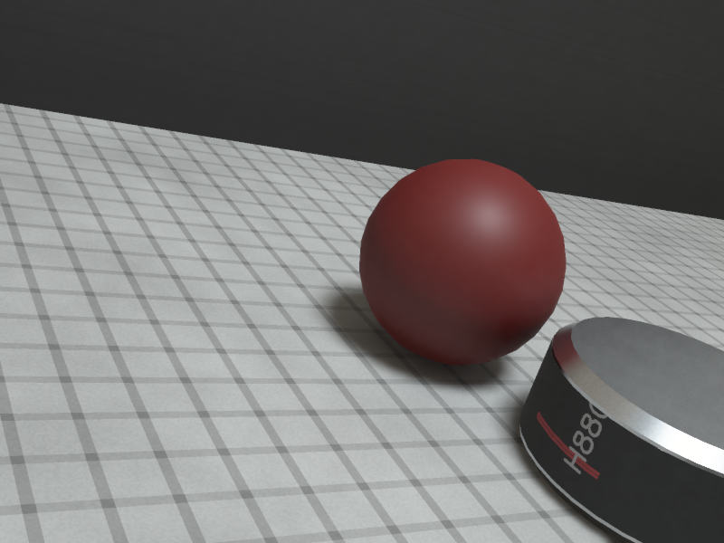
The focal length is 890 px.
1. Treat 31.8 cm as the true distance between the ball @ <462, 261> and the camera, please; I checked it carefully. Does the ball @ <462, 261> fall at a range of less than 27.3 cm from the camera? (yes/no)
No.
